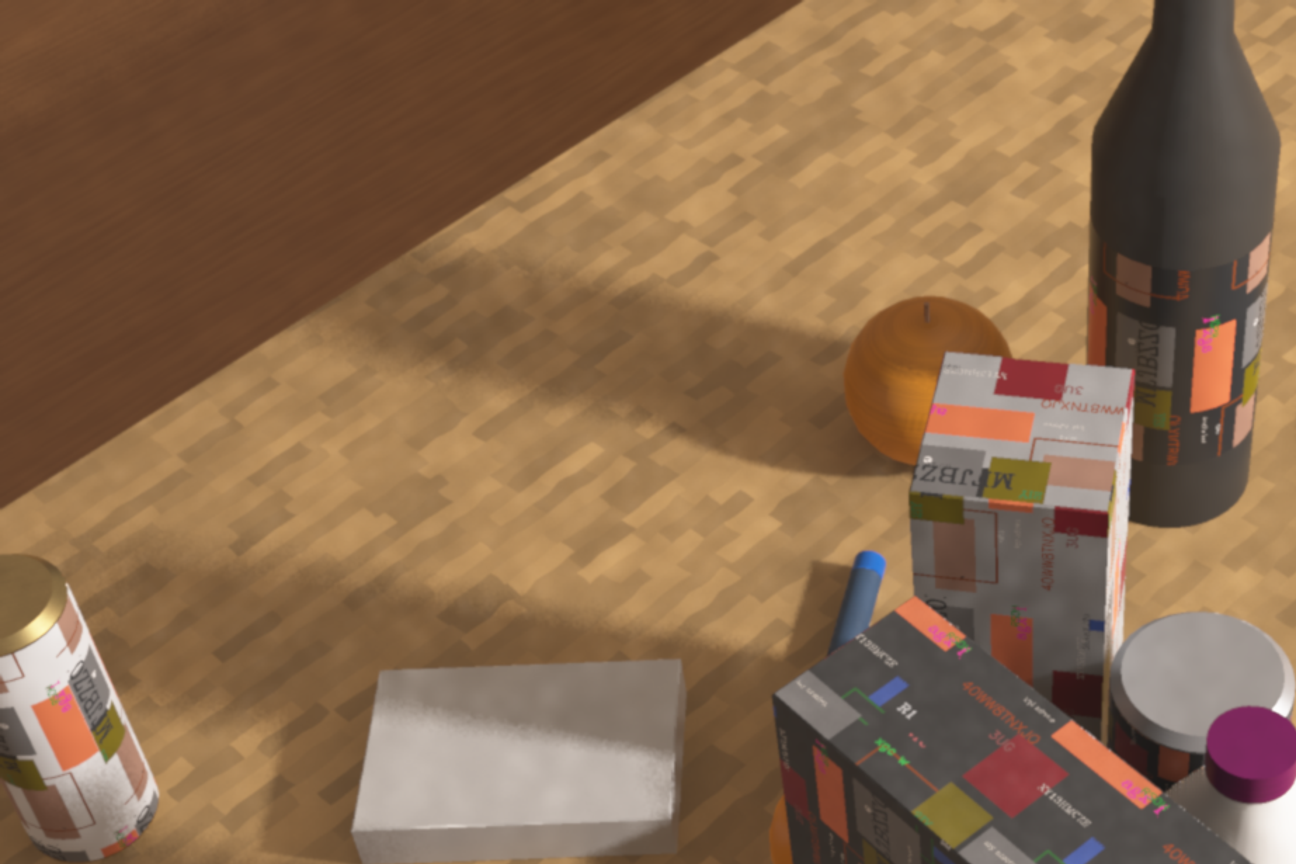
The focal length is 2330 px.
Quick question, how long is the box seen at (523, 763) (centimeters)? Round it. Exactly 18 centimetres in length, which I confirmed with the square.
18 centimetres.

